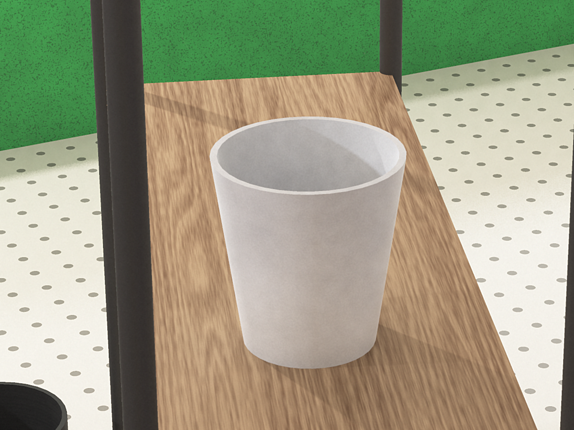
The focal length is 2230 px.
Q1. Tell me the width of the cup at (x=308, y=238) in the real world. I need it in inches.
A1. 2.8 inches

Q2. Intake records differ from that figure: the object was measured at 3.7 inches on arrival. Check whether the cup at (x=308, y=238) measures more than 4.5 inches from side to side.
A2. No

